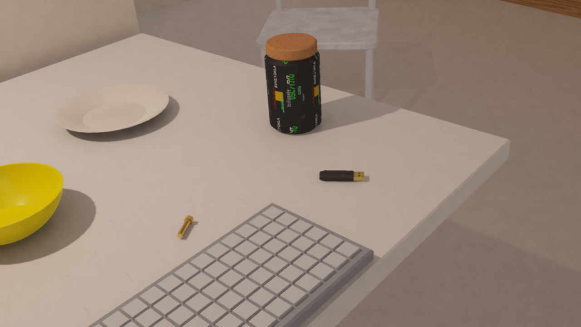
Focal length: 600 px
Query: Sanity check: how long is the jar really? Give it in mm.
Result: 130 millimeters.
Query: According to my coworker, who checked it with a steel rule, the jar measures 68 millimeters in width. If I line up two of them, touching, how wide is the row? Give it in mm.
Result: It works out to 136 millimeters.
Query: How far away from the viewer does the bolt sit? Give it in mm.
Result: The camera is 620 millimeters from the bolt.
